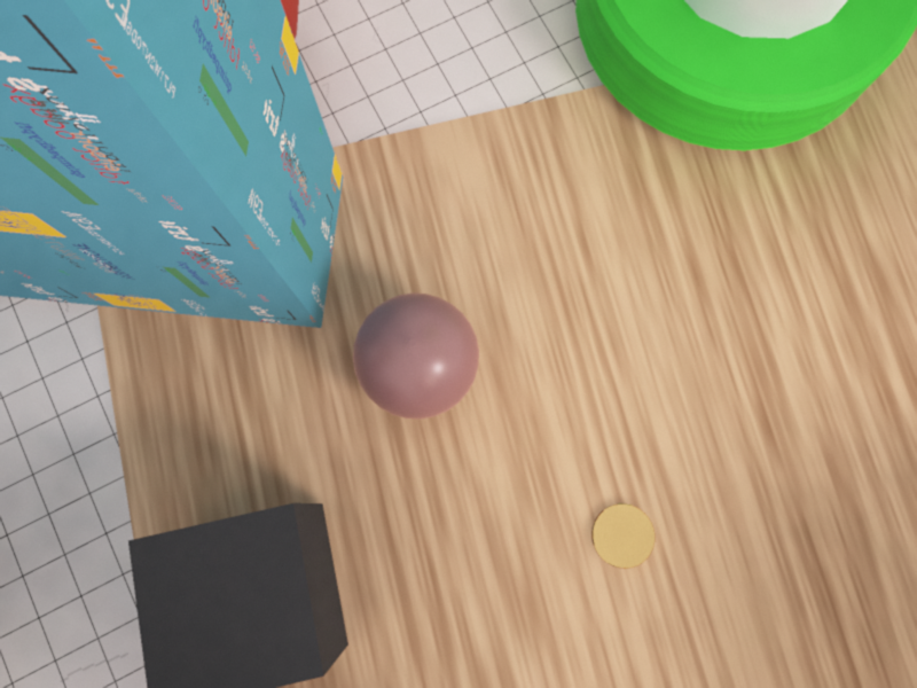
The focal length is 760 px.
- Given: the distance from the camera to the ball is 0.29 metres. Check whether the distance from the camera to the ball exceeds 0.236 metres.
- Yes
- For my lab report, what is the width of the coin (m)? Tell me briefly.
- 0.027 metres
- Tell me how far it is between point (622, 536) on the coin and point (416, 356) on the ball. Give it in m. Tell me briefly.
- It comes to 0.121 metres.
